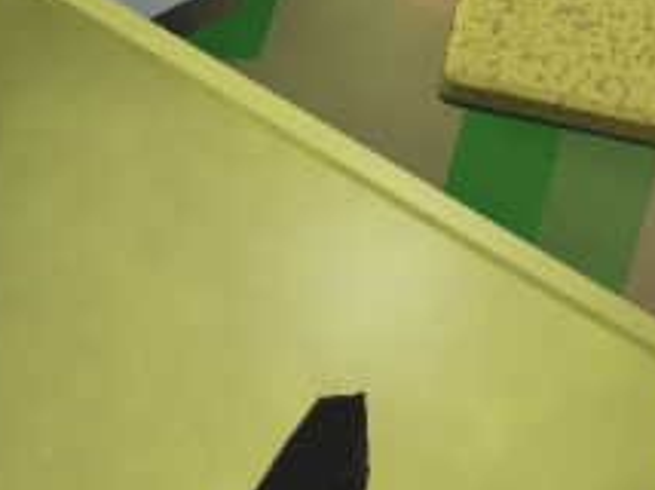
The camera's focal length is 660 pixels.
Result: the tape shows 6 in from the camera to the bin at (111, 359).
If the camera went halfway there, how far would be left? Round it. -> 3 in
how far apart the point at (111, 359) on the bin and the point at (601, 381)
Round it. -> About 4 in
